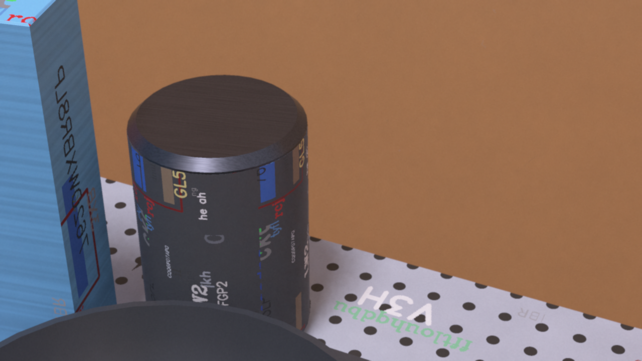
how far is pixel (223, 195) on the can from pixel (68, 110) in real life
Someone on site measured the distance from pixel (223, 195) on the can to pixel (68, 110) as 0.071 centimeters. About 6.8 centimeters, going by the photo. Is 0.071 centimeters a typo?
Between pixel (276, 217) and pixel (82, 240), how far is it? 7.7 centimeters.
